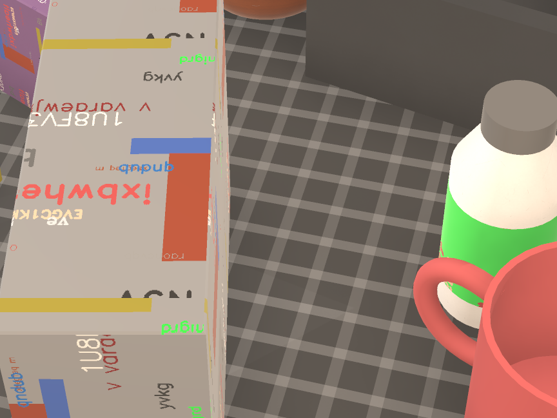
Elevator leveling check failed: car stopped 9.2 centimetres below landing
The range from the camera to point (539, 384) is 59.7 centimetres.
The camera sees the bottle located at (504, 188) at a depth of 56.2 centimetres.
